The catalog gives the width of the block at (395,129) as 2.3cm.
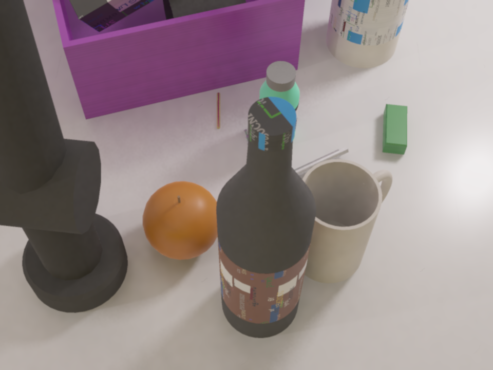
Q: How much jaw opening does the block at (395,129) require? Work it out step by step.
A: True size = 2.3 cm (as stated)
There's nothing to calculate: the width is 2.3 cm.
